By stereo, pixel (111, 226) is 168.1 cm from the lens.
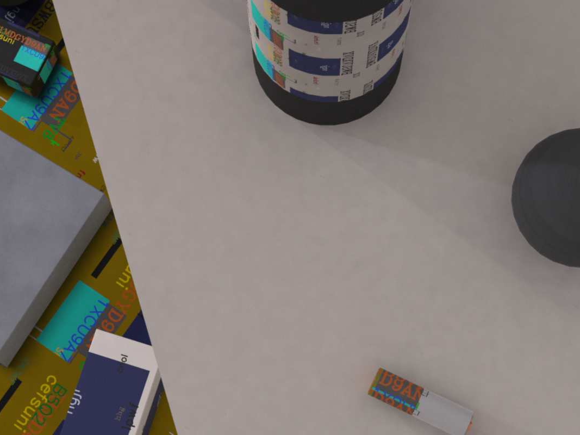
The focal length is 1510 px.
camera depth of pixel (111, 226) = 168.1 cm.
